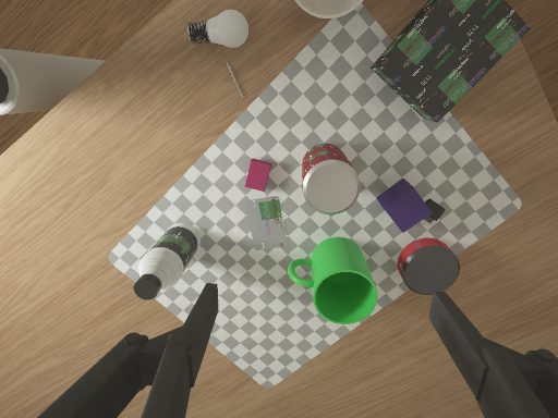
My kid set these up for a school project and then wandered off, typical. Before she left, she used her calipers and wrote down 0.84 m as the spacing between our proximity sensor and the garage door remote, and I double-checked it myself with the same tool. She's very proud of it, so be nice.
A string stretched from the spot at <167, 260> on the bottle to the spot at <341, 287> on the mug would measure 0.27 m.
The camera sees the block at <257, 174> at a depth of 0.51 m.
